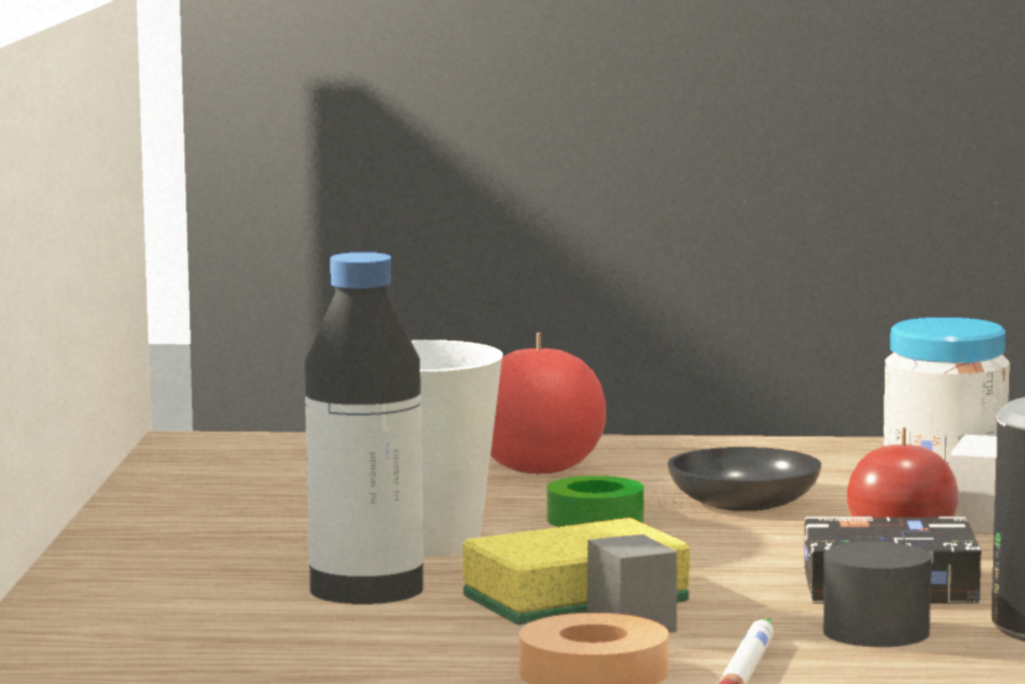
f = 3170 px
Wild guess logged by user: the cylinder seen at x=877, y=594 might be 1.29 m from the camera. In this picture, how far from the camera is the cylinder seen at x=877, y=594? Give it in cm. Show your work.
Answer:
Physical size ≈ 5.1 cm
Edge pixels: (824, 594), (930, 594)
Size in pixels = 930 - 824 = 106 px
Distance from the camera = focal length · physical size / size in pixels = 3170 · 5.1 / 106 = 152.5 cm
